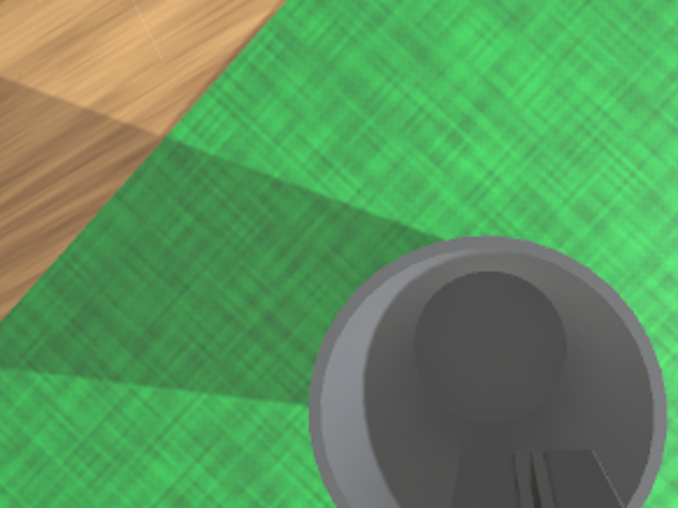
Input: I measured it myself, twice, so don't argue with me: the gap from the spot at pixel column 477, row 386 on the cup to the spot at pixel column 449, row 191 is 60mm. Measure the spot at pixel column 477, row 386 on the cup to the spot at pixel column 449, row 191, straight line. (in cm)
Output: 6 cm.
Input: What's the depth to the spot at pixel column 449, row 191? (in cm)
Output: 23.7 cm.
